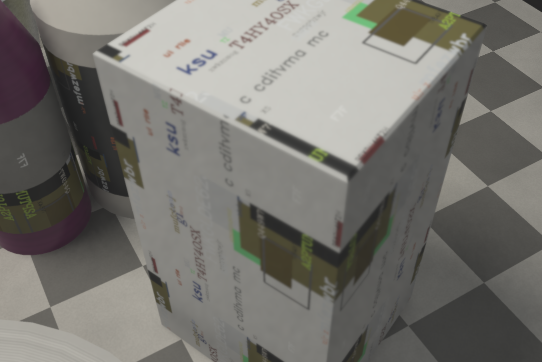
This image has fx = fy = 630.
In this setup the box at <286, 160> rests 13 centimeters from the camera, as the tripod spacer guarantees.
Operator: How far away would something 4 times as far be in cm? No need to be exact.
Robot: 52
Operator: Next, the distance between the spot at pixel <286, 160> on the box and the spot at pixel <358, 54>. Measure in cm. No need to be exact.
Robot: 4
